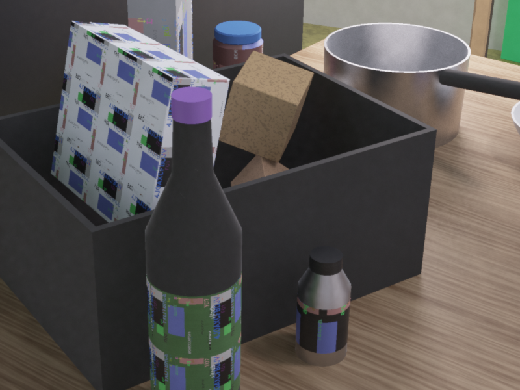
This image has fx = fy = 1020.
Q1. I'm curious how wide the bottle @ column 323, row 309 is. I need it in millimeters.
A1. 48 millimeters.

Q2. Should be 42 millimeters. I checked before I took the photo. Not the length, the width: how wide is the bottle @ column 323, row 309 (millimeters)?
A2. 42 millimeters.

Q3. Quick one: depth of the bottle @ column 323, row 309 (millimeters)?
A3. 813 millimeters.

